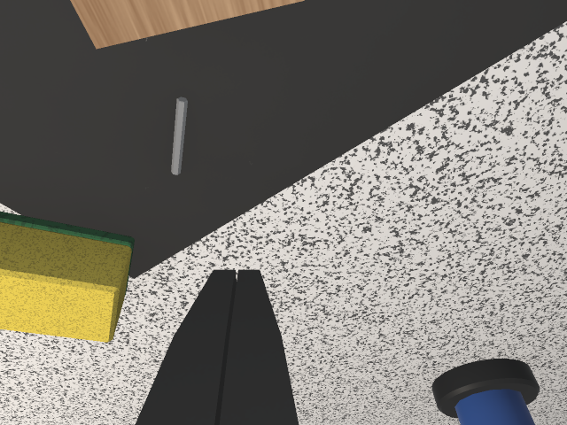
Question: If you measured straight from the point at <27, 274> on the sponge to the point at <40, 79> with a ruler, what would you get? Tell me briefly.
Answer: From the point at <27, 274> on the sponge to the point at <40, 79> it is 8.9 cm.

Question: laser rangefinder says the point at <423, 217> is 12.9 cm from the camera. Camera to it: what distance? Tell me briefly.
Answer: The point at <423, 217> sits 12.9 cm from the camera.

